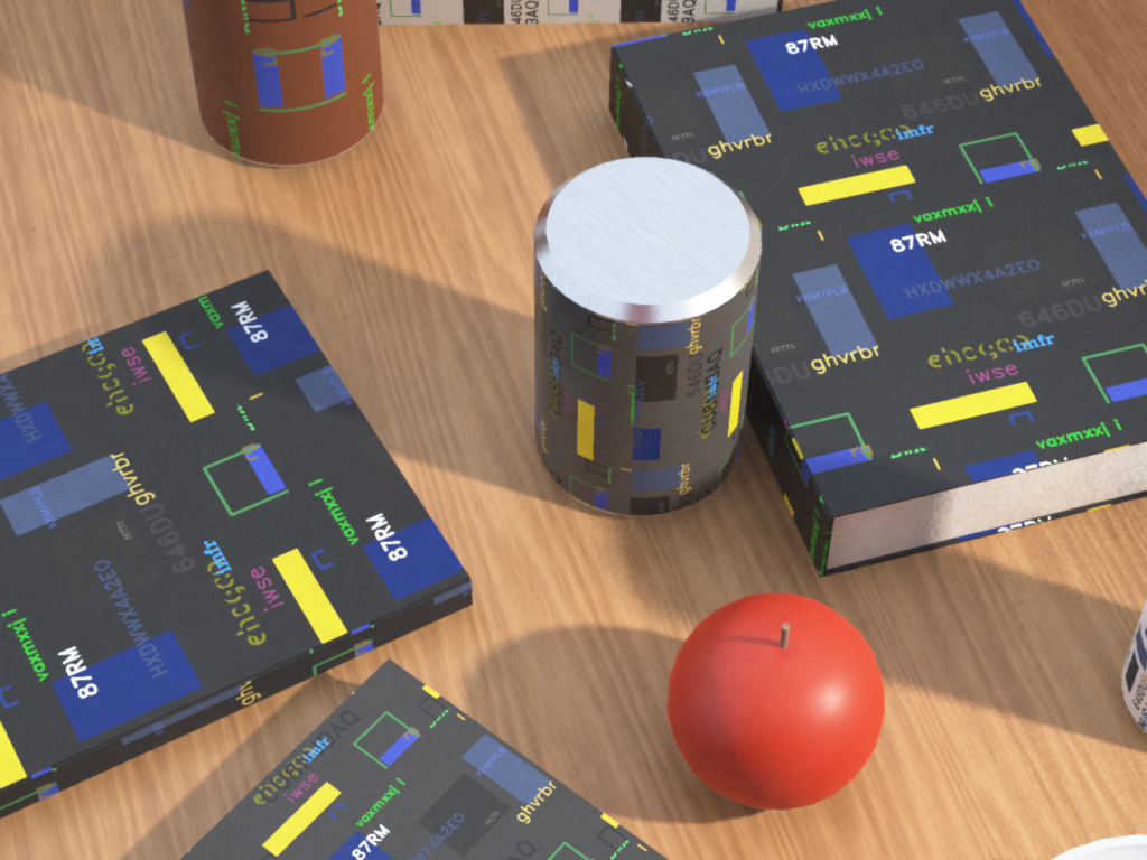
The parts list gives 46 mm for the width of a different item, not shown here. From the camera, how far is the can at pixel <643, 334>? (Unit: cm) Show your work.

True span ≈ 7.2 cm
Edge pixels: (534, 337), (752, 337)
Span in pixels = 752 - 534 = 218 px
Focal length ≈ 2350 px
Depth = focal length * true span / span in pixels = 2350 * 7.2 / 218 = 77.6 cm
